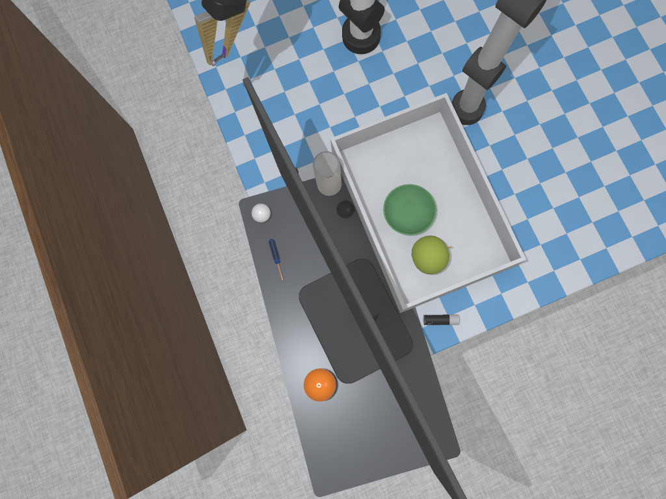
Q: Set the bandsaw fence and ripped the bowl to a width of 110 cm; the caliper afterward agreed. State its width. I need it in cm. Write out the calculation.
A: 110 cm can't be right, so I'll go by the picture.
Depth ≈ 122.4 cm
Edge pixels: (383, 209), (436, 209)
Apparent span = 436 − 383 = 53 px
Focal length ≈ 580 px
True span = depth × apparent span / focal length = 122.4 × 53 / 580 = 11.2 cm
